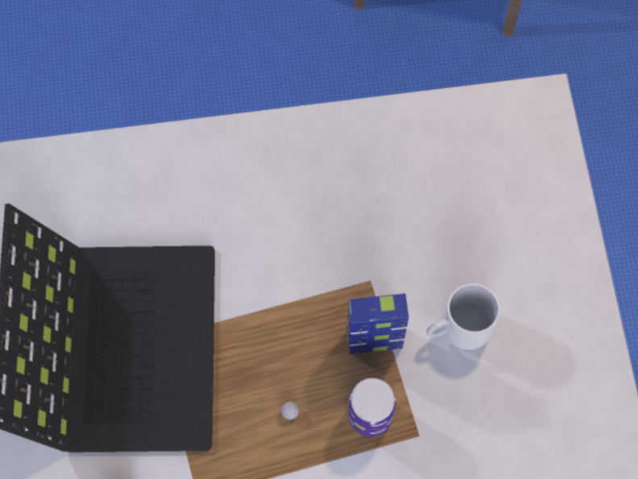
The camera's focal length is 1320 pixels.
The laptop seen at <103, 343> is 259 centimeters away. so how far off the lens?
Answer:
259 centimeters
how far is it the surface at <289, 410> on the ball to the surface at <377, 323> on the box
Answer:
about 26 centimeters
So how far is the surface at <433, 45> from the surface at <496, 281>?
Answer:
about 138 centimeters
